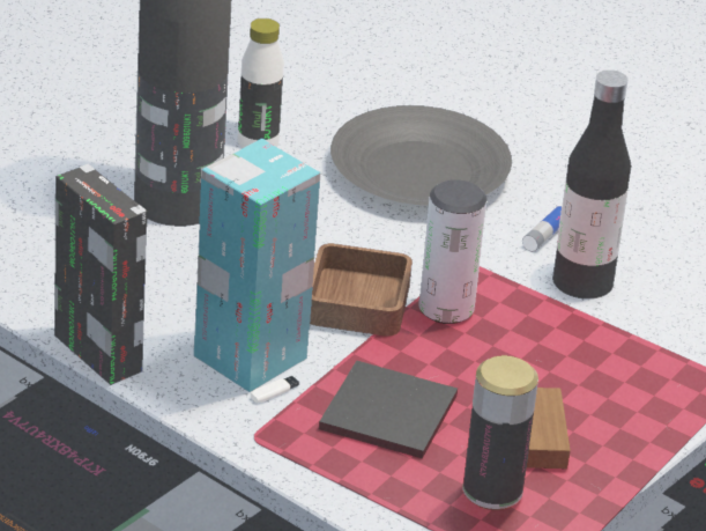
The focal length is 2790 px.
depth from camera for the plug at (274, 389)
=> Around 253 centimeters
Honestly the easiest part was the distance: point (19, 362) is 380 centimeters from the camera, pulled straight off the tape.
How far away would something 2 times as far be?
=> 760 centimeters
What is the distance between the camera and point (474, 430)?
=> Around 240 centimeters
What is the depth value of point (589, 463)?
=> Around 250 centimeters
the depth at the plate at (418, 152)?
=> Around 289 centimeters
